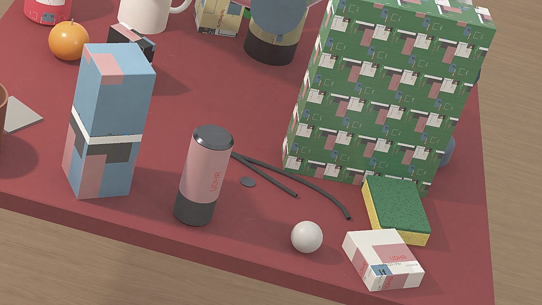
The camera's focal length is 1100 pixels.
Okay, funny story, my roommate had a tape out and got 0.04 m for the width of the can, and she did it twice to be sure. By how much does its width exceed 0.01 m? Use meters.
0.03 m.

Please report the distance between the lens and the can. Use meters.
Roughly 1.07 m.

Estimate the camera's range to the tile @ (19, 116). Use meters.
Roughly 1.18 m.

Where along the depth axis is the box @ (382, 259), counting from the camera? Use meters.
Roughly 1.11 m.

